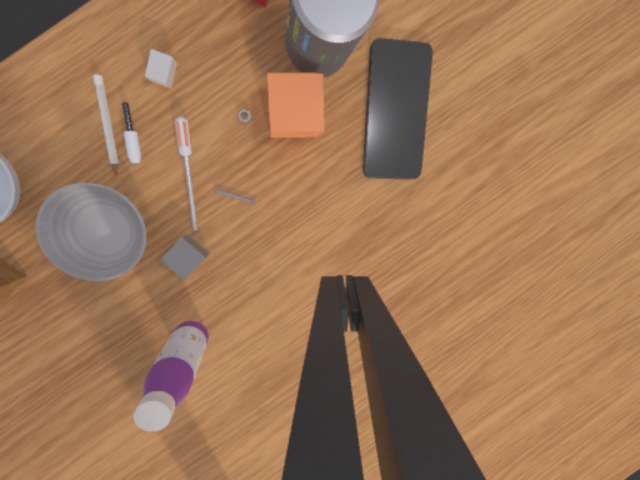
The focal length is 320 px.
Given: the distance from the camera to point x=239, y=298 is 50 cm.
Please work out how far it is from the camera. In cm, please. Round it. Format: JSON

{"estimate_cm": 50}

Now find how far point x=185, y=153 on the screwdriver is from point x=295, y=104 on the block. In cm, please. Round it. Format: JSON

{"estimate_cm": 16}

